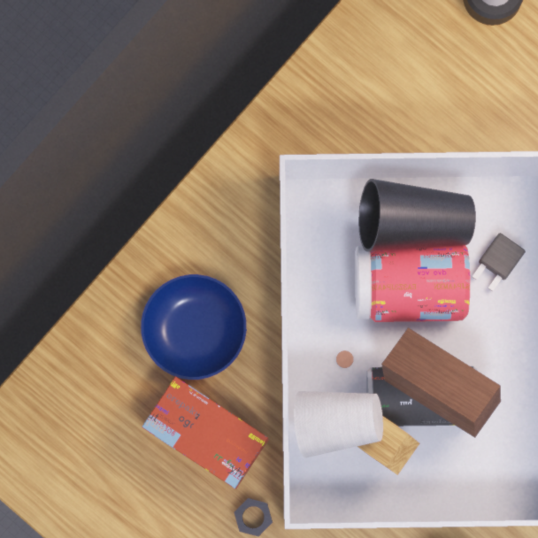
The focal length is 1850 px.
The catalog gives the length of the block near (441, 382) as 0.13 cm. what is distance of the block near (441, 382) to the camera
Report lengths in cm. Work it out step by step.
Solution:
0.13 cm can't be right, so I'll go by the picture.
Actual size ≈ 12.5 cm
Opposite edges: (392, 350), (491, 413)
Size in pixels = √((491 − 392)² + (413 − 350)²) = 117 px
Depth = focal length × actual size / size in pixels = 1850 × 12.5 / 117 = 197.6 cm
